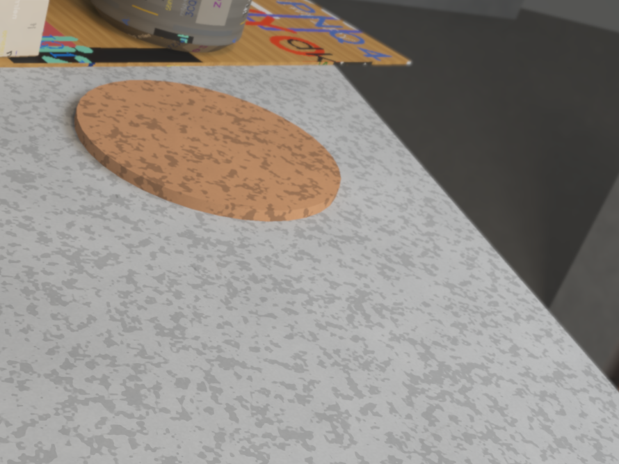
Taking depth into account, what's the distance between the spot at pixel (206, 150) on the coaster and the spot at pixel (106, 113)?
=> ~3.6 centimetres
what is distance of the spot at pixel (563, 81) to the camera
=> ~462.3 centimetres
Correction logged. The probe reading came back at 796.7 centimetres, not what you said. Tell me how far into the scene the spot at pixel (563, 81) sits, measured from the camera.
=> 796.7 centimetres
